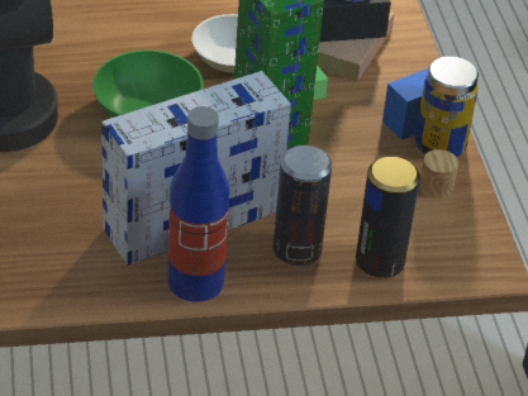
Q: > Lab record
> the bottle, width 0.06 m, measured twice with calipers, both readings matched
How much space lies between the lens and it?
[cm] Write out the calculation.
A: Real size ≈ 6.0 cm (as stated)
Edges: (169, 203), (227, 205)
Apparent size = √((227 - 169)² + (205 - 203)²) = 58 px
Focal length ≈ 1500 px
Depth = focal length · real size / apparent size = 1500 · 6.0 / 58 = 155.2 cm
